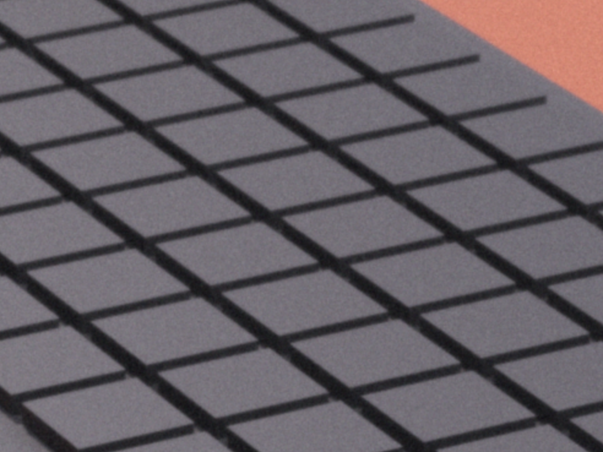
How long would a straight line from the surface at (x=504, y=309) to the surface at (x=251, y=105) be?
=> 8.7 cm
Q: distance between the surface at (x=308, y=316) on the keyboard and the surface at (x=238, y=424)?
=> 3.5 cm
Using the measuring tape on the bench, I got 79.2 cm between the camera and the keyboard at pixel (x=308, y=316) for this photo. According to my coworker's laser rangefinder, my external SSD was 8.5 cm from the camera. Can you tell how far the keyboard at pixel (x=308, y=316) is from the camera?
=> 79.2 cm
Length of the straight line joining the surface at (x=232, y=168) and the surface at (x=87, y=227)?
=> 3.1 cm
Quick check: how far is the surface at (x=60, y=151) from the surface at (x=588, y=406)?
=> 11.1 cm
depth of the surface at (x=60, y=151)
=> 84.7 cm
